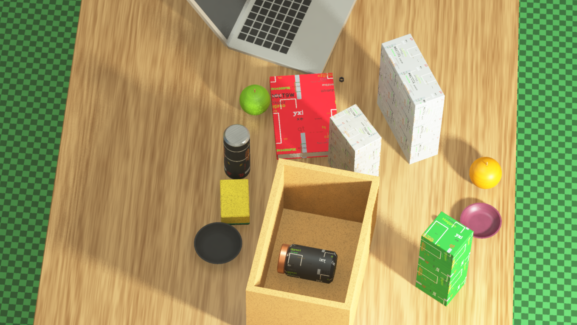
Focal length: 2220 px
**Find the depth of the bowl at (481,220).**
Approximately 4.45 m.

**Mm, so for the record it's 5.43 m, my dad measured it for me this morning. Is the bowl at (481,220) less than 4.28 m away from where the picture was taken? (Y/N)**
N.

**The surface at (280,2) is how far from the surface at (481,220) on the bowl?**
Approximately 0.81 m.

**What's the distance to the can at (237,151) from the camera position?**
Approximately 5.38 m.

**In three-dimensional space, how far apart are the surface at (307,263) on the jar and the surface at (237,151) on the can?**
Approximately 0.33 m.

